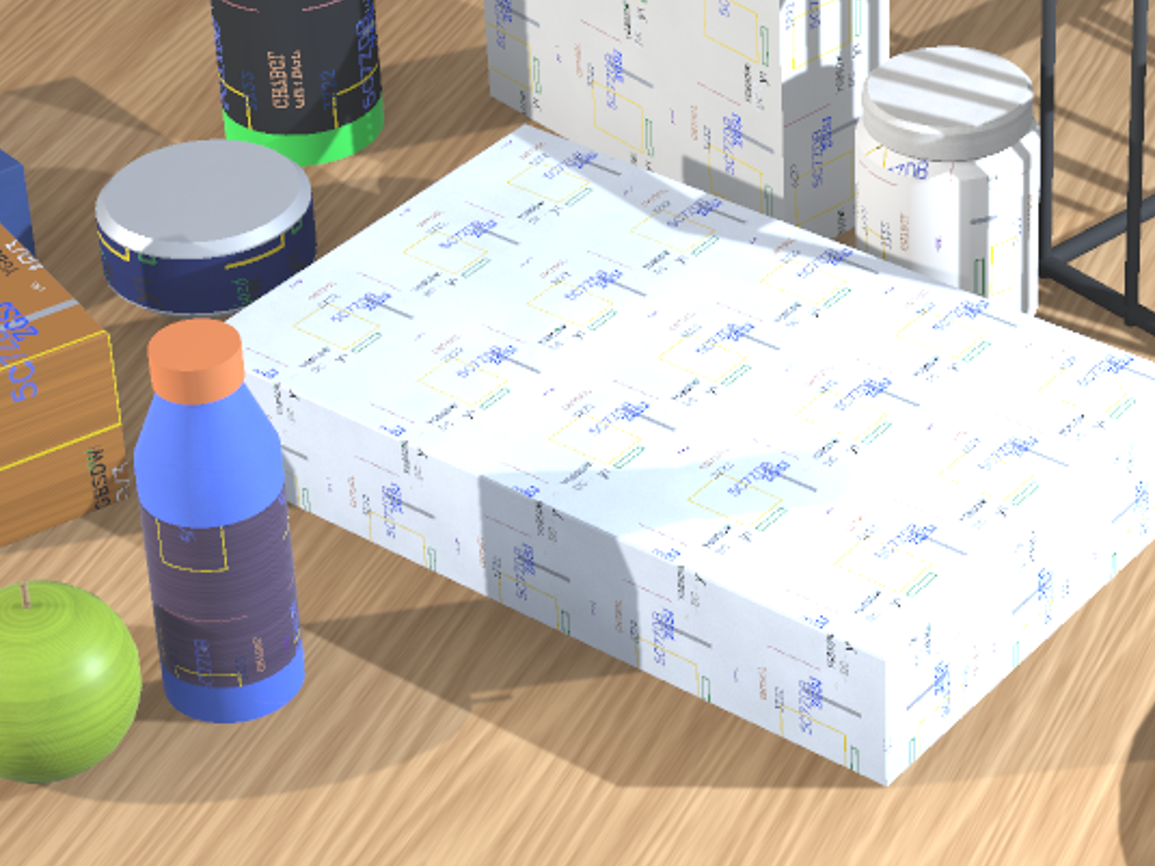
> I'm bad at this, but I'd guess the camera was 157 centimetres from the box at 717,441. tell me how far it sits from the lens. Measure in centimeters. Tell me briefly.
I'd estimate 129 centimetres.
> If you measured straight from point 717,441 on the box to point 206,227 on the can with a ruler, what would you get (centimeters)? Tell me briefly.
Looks like 26 centimetres.
